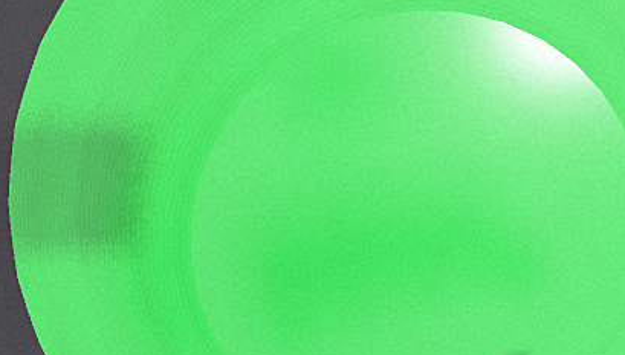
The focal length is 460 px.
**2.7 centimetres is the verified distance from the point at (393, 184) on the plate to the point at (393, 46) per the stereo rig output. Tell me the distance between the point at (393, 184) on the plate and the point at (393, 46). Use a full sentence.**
Measured in 3D, the distance from the point at (393, 184) on the plate to the point at (393, 46) is 2.7 centimetres.

